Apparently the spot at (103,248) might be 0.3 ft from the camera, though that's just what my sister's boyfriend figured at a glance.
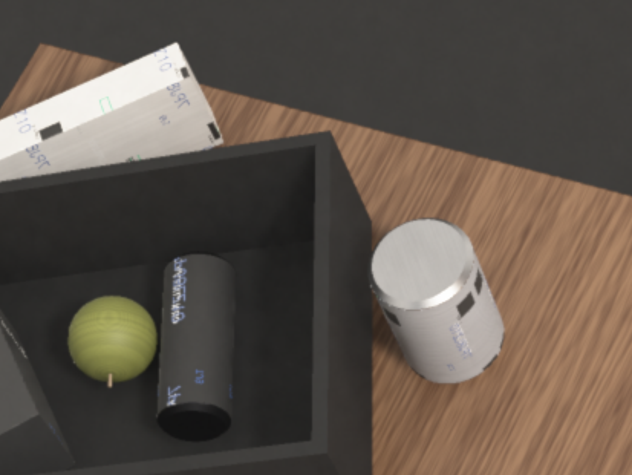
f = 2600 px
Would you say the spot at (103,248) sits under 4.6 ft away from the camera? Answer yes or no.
No
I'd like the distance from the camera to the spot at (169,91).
6.4 ft
